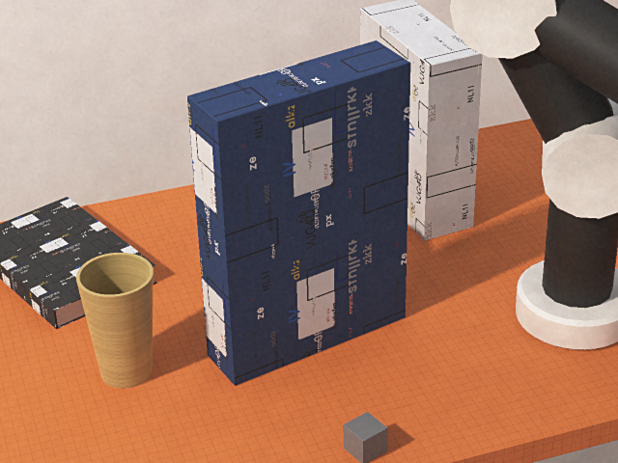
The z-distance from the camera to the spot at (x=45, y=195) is 1692 millimetres.
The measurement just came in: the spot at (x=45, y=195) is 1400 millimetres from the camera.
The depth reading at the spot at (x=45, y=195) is 1400 millimetres.
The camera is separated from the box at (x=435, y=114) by 1150 millimetres.
